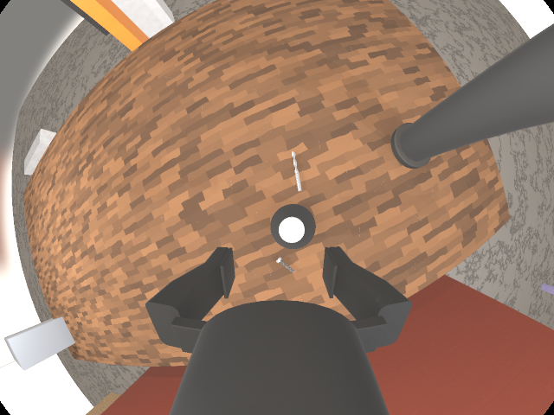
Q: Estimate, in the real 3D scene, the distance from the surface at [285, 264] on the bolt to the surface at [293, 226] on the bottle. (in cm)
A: 15
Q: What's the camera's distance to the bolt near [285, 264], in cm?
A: 36.8
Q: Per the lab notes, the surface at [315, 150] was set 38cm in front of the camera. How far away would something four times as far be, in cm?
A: 152
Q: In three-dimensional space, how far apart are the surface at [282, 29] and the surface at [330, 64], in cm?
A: 16
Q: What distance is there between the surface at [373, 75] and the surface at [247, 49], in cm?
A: 29.5
